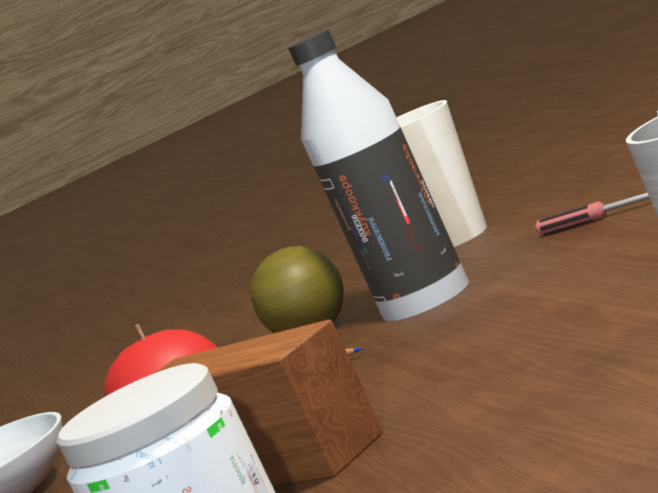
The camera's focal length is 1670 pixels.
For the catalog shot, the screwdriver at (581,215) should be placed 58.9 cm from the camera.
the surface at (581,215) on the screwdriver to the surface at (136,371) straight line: 33.9 cm
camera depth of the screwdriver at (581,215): 115.5 cm
